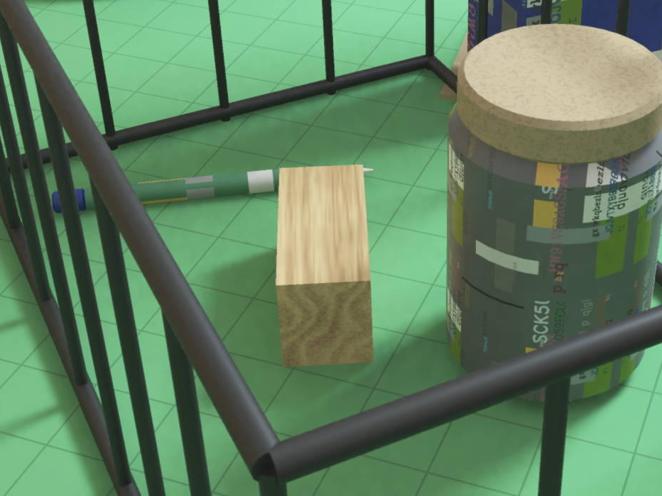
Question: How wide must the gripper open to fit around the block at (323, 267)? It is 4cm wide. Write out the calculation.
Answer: Actual size: about 4.0 cm (your figure)
So the width is 4.0 cm.
